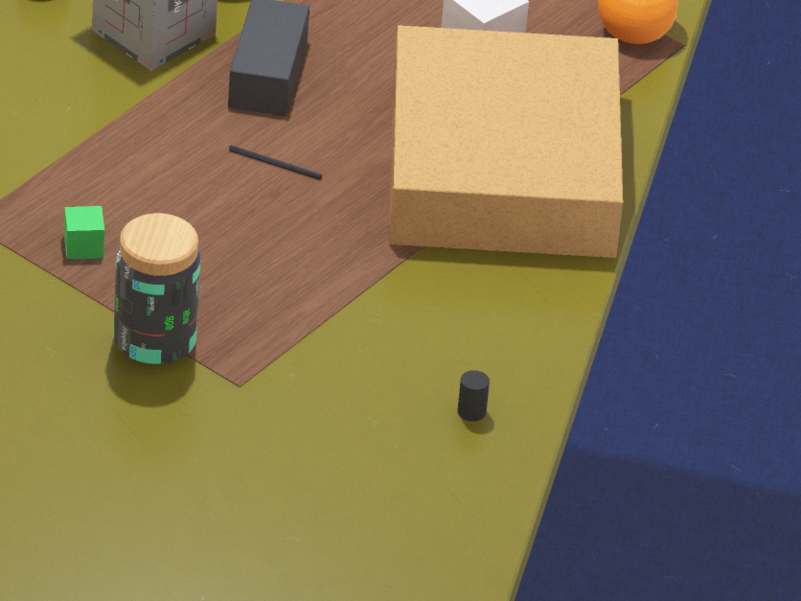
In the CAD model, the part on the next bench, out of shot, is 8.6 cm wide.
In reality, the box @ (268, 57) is 5 cm wide.
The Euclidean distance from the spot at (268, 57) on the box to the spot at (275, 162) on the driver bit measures 10 cm.
